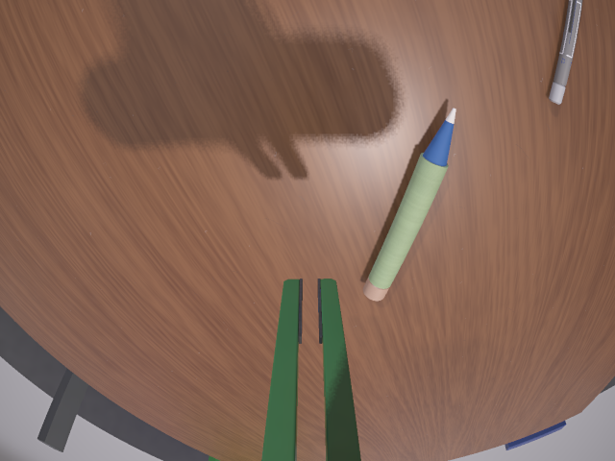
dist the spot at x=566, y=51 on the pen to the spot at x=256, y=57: 17 centimeters.
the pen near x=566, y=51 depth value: 11 centimeters.
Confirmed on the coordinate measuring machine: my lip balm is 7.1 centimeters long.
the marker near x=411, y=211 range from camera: 17 centimeters.
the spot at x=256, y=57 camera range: 14 centimeters.
